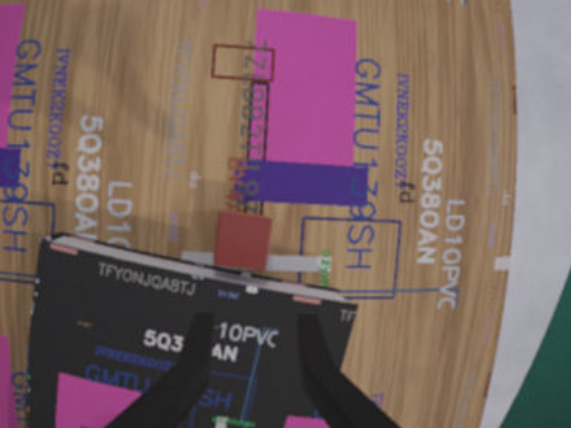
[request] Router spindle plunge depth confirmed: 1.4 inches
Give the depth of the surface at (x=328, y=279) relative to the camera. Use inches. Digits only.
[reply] 9.9
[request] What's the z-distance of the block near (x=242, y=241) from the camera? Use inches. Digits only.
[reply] 8.5
